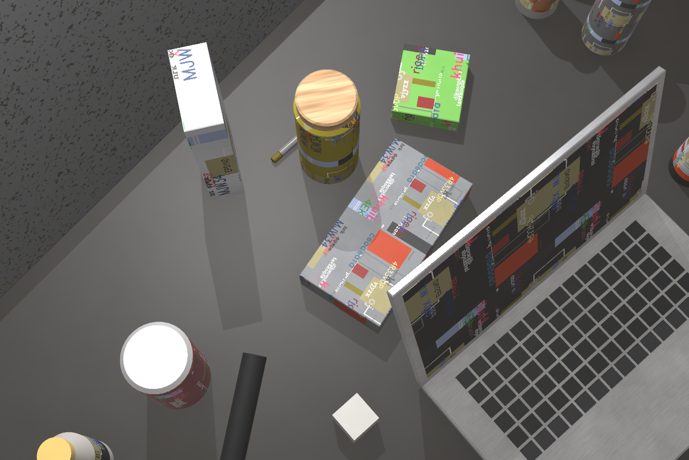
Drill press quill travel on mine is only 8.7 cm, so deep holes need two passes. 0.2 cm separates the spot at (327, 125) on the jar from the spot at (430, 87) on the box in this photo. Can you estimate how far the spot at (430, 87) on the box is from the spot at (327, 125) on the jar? 0.2 cm can't be right. It looks like about 20 cm.
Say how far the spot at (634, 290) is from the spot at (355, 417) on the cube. around 32 cm
